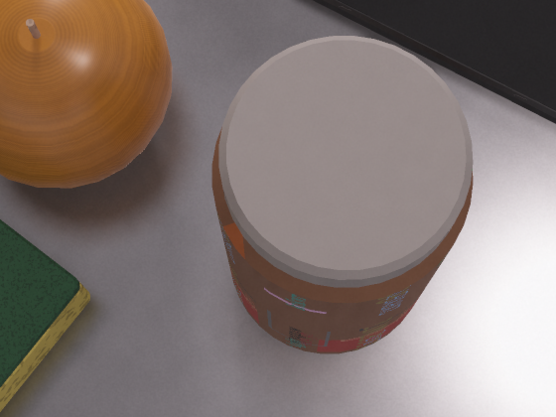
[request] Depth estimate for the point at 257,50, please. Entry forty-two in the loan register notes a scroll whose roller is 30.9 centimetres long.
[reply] about 44.8 centimetres
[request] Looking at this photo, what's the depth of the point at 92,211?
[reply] about 43.3 centimetres
